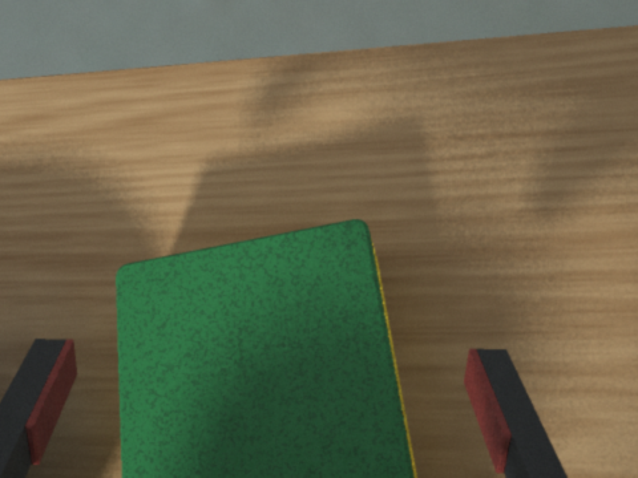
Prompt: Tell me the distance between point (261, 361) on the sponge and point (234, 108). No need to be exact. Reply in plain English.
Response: Around 10 cm, point to point.

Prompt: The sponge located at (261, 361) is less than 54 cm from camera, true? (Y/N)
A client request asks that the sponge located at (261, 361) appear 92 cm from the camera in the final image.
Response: Y

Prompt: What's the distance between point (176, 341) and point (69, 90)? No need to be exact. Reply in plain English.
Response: About 12 cm.

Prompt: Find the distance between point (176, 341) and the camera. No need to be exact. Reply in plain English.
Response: Its depth is about 19 cm.

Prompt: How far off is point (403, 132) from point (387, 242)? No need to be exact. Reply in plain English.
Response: Roughly 4 cm.

